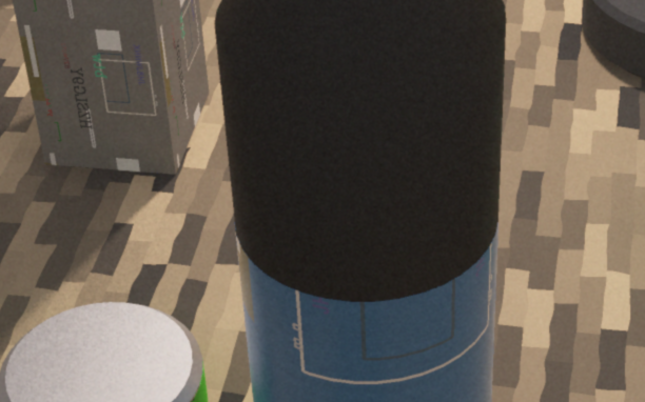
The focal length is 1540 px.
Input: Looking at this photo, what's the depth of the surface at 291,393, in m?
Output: That's 0.519 meters.
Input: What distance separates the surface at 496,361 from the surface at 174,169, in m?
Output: That's roughly 0.208 meters.
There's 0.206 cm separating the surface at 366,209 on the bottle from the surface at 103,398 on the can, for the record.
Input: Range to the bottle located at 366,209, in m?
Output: The bottle located at 366,209 sits about 0.456 meters away.
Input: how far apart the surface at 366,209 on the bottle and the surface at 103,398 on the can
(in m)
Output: Roughly 0.206 meters. The 0.206 cm figure must have the wrong number or unit.
